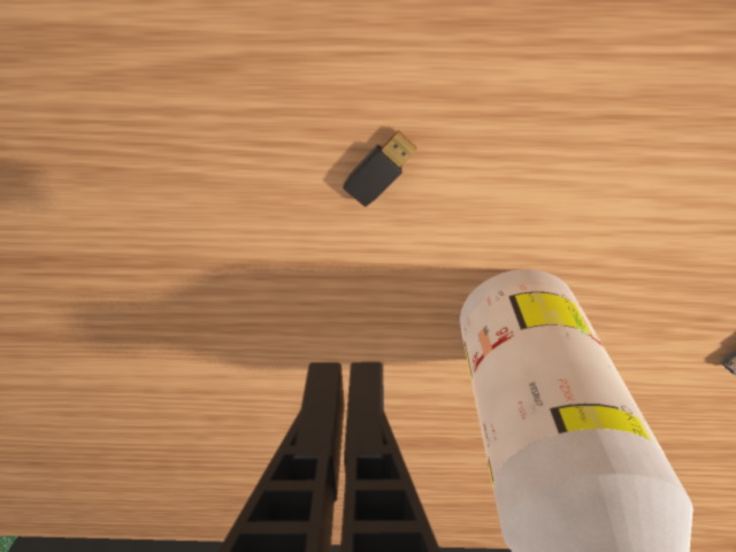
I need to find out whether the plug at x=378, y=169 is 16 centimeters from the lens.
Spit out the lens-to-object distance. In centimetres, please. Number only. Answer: 21.2
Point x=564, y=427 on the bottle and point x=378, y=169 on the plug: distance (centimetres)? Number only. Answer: 13.6
